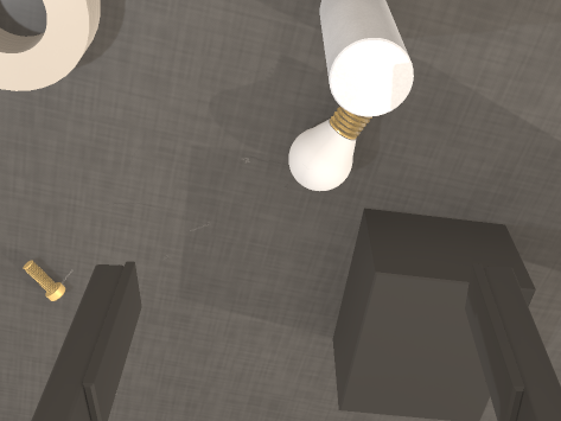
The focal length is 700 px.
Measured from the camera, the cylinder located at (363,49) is 0.21 meters away.
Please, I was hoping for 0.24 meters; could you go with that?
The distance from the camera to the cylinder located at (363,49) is 0.21 meters.
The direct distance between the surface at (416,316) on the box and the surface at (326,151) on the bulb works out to 0.08 meters.
